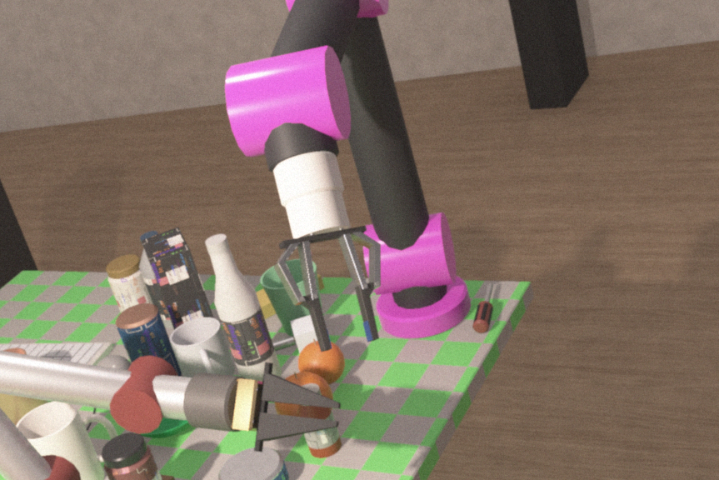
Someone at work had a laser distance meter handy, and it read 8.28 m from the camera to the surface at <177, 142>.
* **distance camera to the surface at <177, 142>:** 8.28 m
